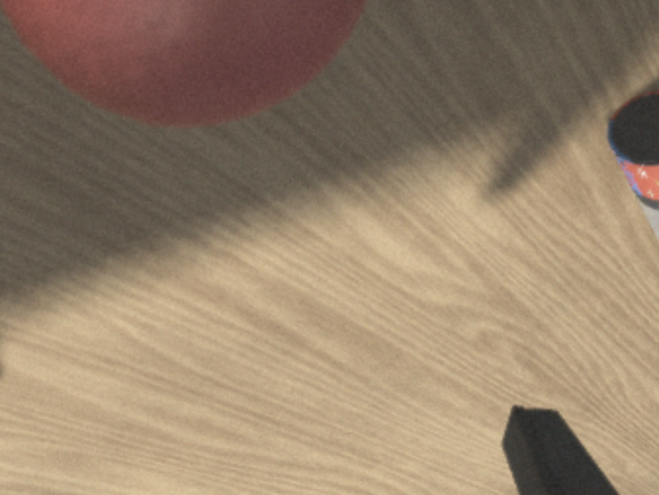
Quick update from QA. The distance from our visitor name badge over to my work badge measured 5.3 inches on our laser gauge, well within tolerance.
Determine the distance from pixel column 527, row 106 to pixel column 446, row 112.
0.8 inches

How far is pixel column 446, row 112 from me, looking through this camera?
6.2 inches

